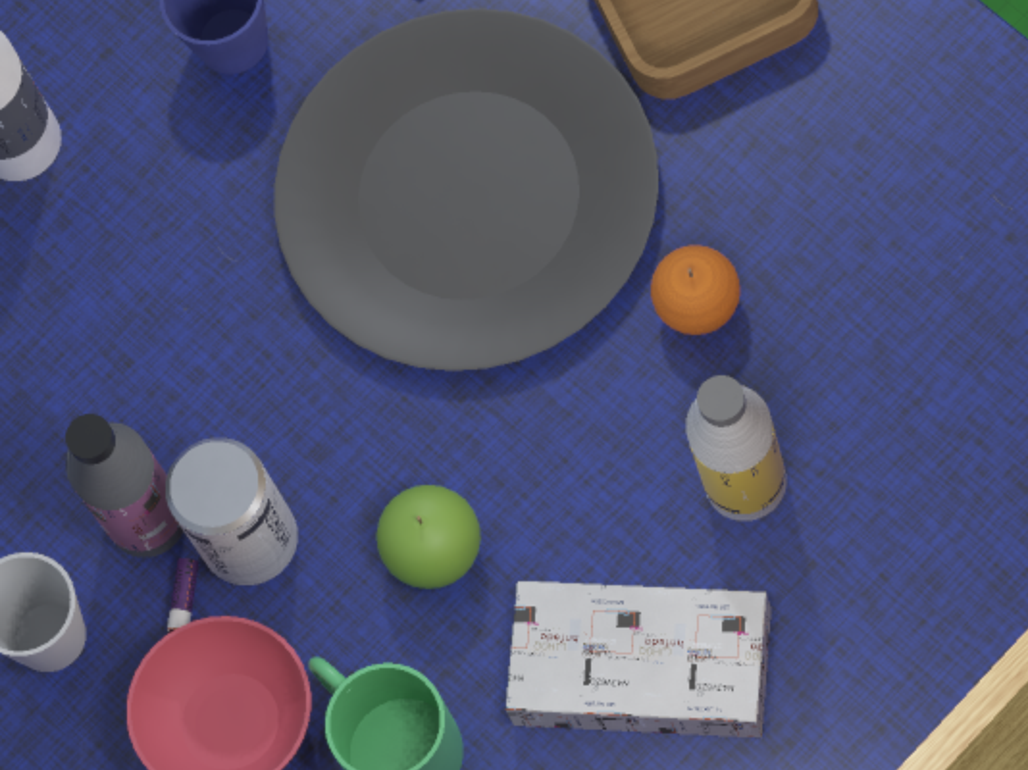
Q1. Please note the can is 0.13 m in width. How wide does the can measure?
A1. 0.13 m.

